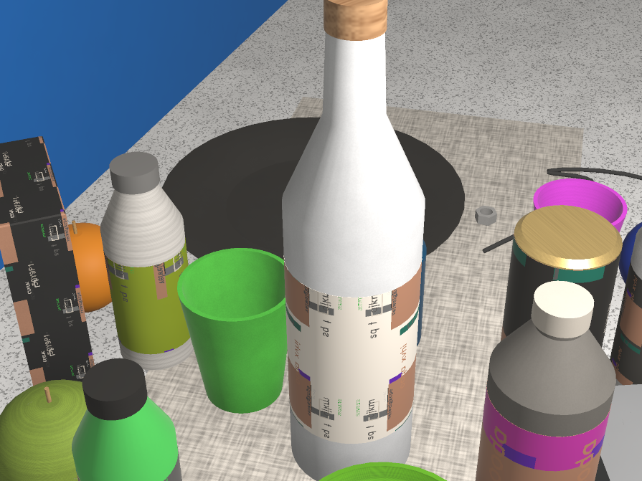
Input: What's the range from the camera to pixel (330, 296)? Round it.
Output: 53 cm
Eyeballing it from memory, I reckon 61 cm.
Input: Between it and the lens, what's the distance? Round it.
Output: 53 cm
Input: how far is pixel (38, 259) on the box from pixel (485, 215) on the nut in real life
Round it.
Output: 40 cm
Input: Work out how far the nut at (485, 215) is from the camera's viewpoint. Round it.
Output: 83 cm
